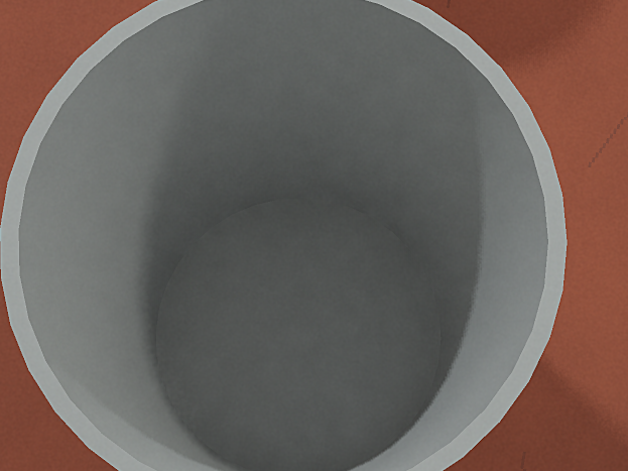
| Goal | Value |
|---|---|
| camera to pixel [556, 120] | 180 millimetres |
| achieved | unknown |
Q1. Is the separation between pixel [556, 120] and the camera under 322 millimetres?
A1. No

